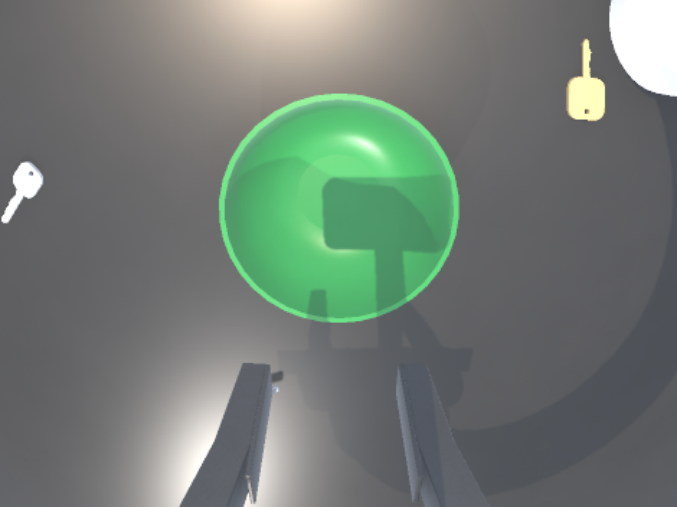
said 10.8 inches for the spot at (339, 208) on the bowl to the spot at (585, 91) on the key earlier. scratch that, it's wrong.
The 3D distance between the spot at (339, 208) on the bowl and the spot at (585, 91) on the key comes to 6.9 inches.
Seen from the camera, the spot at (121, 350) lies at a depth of 13.1 inches.
